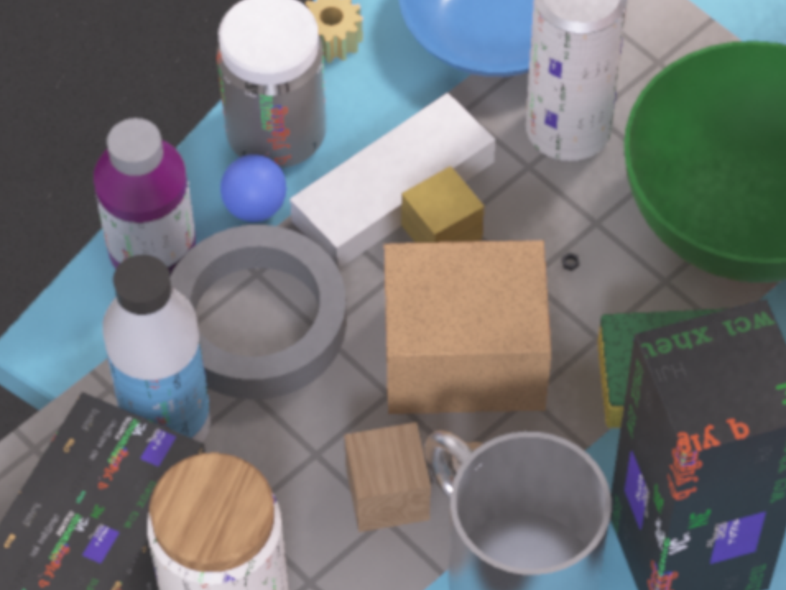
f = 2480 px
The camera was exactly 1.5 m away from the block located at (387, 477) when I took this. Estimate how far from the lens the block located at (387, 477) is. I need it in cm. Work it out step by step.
Depth = 150.0 cm, as given
So the depth is 150.0 cm.
